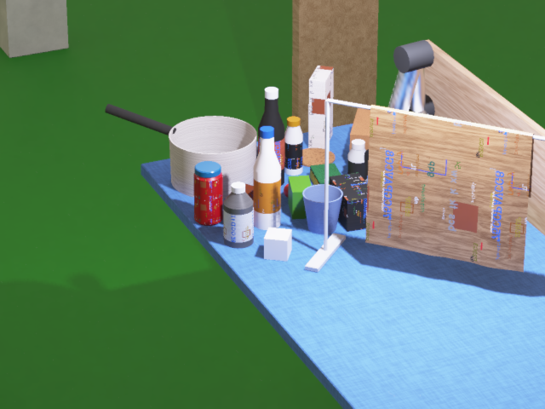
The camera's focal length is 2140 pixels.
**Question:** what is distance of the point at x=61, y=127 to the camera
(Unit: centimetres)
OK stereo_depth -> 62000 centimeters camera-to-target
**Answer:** Roughly 705 centimeters. The 62000 centimeters figure must have the wrong number or unit.

